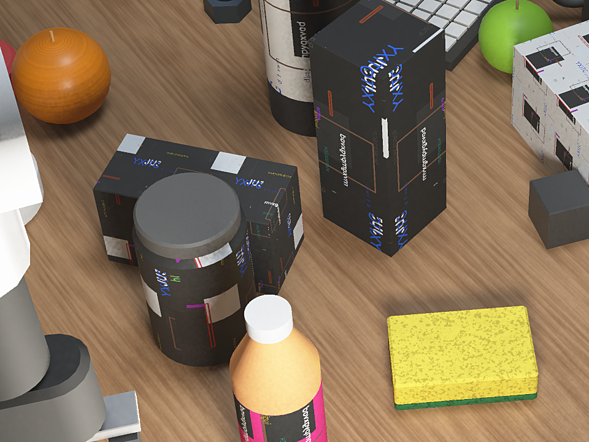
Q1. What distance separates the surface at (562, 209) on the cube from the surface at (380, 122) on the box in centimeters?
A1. 17

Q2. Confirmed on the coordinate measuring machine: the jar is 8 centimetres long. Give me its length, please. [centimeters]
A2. 8

